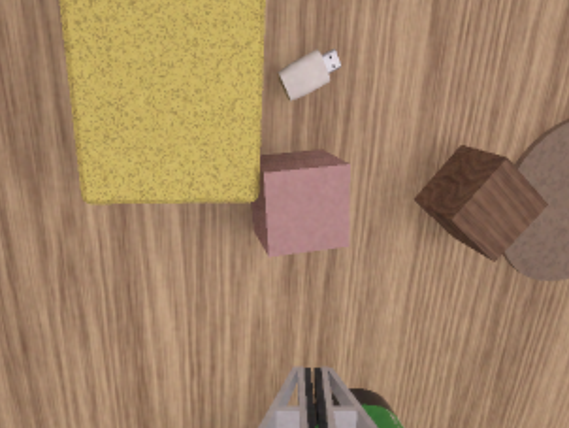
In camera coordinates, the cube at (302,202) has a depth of 7in.
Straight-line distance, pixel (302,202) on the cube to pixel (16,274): 5in.
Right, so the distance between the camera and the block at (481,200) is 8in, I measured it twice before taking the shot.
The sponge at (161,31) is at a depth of 6in.
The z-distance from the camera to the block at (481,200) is 8in.
